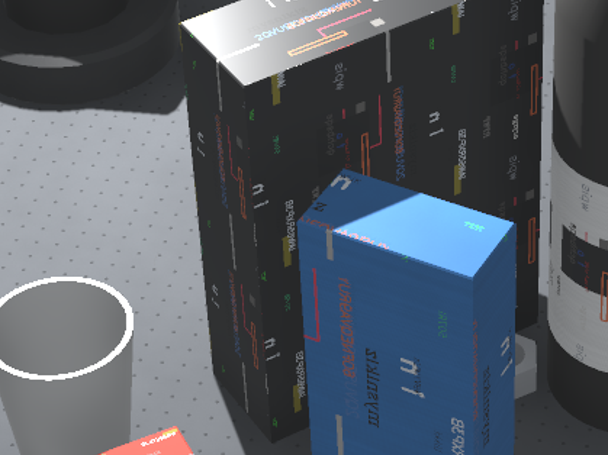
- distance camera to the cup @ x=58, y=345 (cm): 115.9
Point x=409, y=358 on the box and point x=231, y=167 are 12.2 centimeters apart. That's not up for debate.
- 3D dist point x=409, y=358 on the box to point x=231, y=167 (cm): 12.2
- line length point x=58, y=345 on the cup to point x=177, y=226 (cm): 17.1
